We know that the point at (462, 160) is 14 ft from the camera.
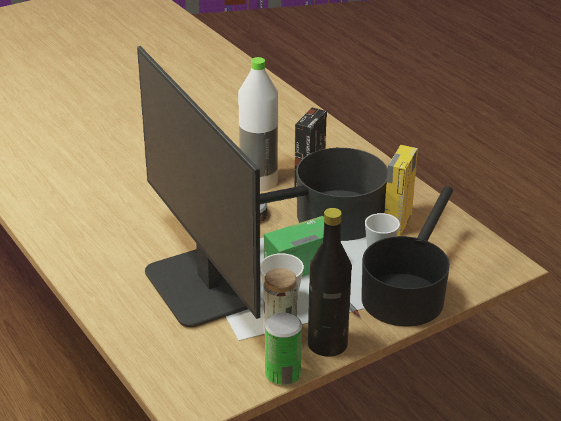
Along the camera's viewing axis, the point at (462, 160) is 14 ft out.
